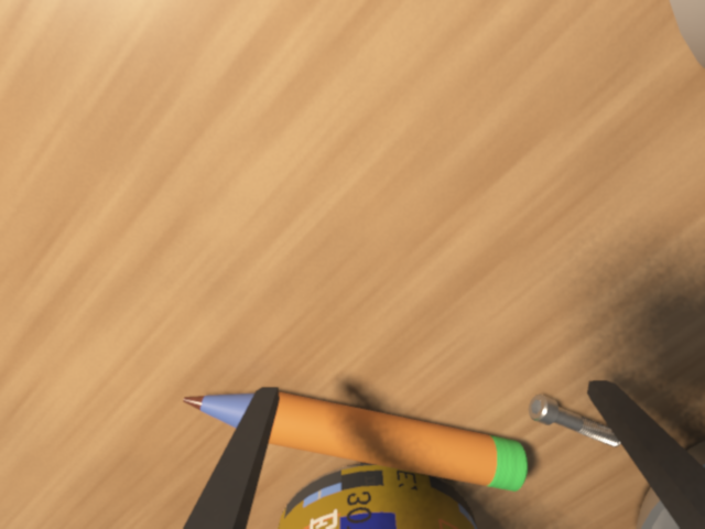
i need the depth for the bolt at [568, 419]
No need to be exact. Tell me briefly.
The depth of the bolt at [568, 419] is 12 cm.
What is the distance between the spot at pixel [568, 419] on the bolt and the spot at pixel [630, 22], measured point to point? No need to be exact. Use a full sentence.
Measured in 3D, the distance from the spot at pixel [568, 419] on the bolt to the spot at pixel [630, 22] is 10 cm.
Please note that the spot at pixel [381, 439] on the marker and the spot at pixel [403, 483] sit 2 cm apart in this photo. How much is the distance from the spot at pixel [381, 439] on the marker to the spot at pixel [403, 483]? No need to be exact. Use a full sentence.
Going straight from the spot at pixel [381, 439] on the marker to the spot at pixel [403, 483] covers 2 cm.
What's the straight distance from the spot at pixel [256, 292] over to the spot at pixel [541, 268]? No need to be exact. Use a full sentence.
The vector from the spot at pixel [256, 292] to the spot at pixel [541, 268] has a length of 8 cm.
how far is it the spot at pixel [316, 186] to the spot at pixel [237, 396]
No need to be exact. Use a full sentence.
Measured point to point, the spot at pixel [316, 186] and the spot at pixel [237, 396] are 6 cm apart.
